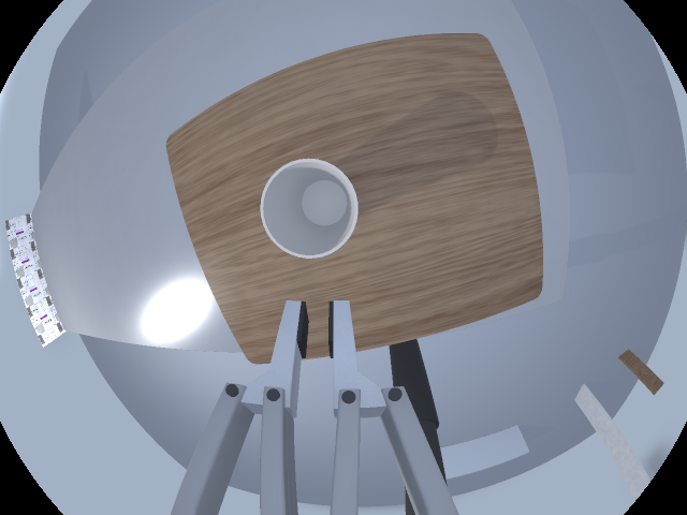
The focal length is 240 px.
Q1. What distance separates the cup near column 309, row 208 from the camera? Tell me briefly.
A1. Looks like 29.3 cm.

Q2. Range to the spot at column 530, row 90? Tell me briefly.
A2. 21 cm from the camera.

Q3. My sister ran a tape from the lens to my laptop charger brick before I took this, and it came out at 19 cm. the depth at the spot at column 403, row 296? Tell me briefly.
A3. The spot at column 403, row 296 sits about 32 cm away.

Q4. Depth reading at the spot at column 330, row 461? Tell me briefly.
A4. Close to 173.9 cm.

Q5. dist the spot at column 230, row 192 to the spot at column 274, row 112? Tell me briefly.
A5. roughly 12.7 cm

